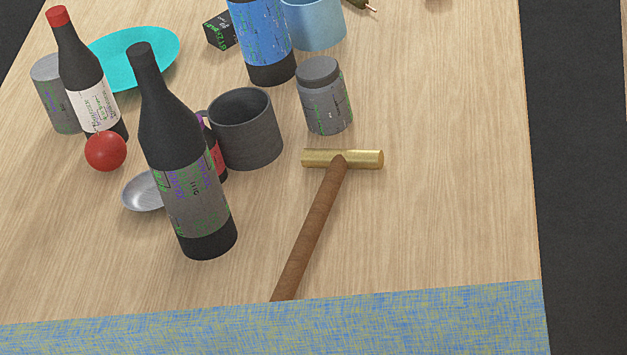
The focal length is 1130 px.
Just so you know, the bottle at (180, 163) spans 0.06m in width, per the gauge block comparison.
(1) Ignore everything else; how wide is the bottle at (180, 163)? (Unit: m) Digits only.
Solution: 0.06
